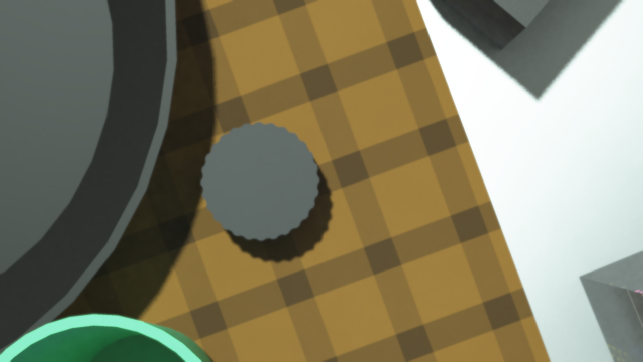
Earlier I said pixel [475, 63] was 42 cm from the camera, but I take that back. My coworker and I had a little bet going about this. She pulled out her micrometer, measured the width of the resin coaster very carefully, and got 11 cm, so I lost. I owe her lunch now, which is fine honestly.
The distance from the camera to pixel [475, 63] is 43 cm.
